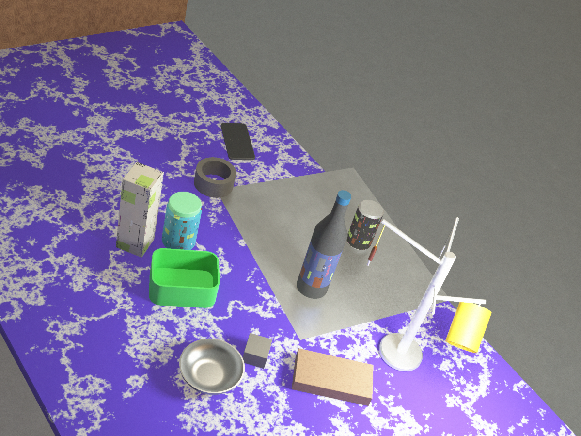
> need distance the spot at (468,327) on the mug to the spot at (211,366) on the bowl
Approximately 0.54 m
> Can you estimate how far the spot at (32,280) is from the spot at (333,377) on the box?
Approximately 0.69 m
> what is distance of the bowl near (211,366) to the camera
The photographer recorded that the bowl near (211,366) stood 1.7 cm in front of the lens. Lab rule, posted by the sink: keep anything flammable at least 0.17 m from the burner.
That 1.7 cm doesn't fit this picture. I'd estimate 1.68 m.
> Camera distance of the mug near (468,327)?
Approximately 1.66 m
